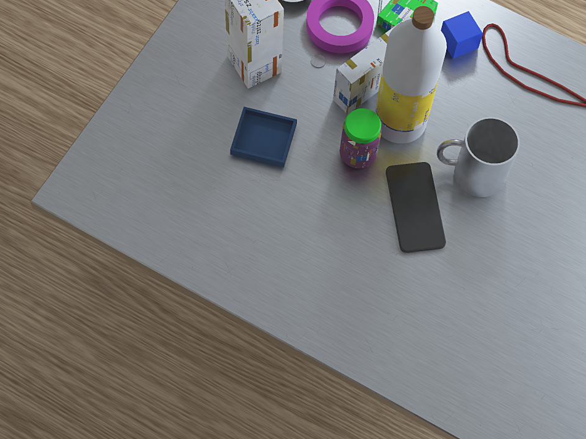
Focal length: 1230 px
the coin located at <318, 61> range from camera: 7 ft.
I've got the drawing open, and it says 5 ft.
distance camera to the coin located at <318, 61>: 5 ft.
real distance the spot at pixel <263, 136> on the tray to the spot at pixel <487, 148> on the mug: 1 ft.
